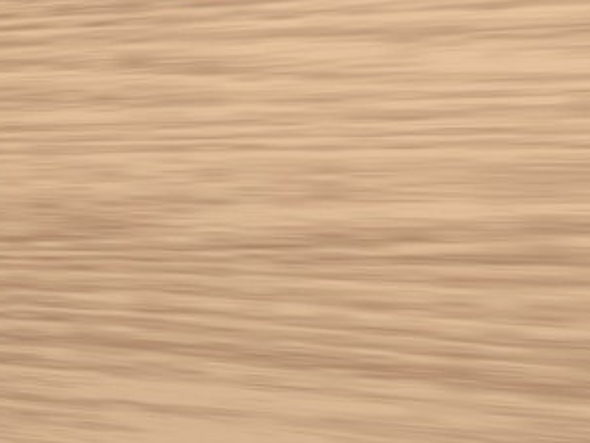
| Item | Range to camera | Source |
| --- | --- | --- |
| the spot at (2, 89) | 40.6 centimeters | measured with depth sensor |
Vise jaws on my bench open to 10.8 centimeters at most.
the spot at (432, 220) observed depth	36.2 centimeters
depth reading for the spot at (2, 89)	40.6 centimeters
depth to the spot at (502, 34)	34.4 centimeters
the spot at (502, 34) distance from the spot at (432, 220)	6.5 centimeters
